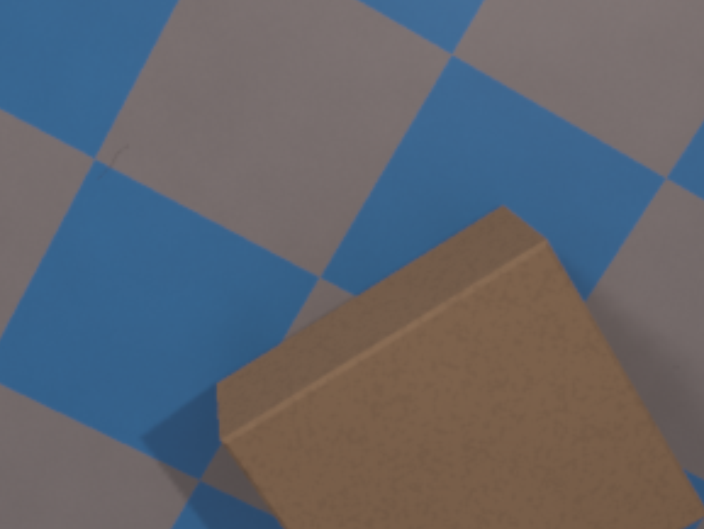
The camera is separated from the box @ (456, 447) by 0.177 meters.
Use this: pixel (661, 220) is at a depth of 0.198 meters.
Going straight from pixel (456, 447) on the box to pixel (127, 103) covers 0.079 meters.
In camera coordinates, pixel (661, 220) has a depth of 0.198 meters.
